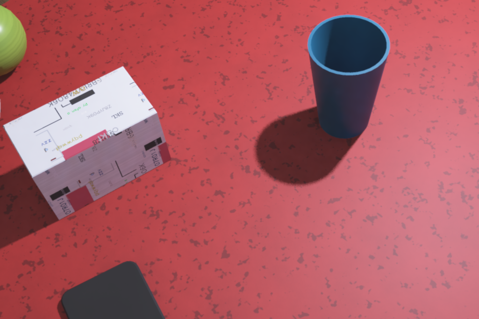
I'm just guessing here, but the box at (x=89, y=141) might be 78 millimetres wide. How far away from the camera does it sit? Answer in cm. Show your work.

True span ~ 12.7 cm
Opposite edges: (29, 173), (152, 106)
Apparent span = sqrt((152 - 29)**2 + (173 - 106)**2) = 140 px
Focal length ~ 680 px
Distance from the camera = focal length * true span / apparent span = 680 * 12.7 / 140 = 61.7 cm
